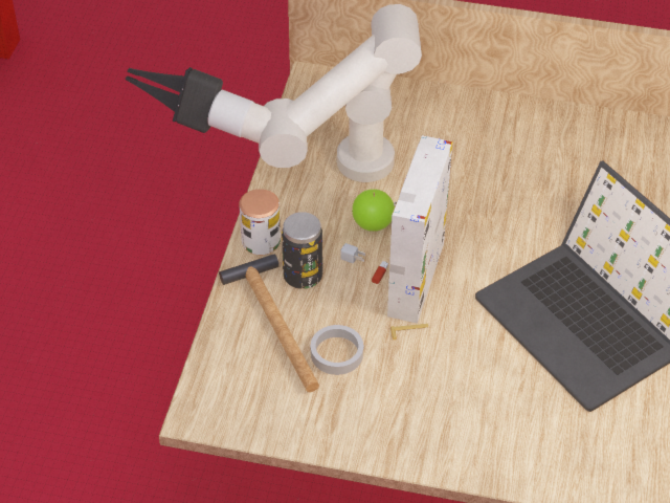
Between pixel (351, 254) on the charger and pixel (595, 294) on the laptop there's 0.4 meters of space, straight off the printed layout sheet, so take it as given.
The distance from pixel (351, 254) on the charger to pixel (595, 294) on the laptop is 0.4 meters.
